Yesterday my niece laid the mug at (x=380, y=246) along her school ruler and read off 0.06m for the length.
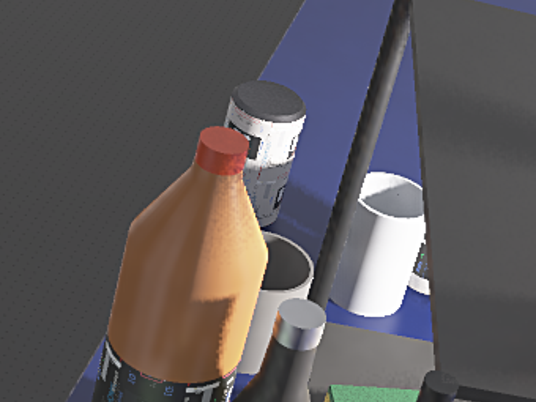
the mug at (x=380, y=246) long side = 0.06m
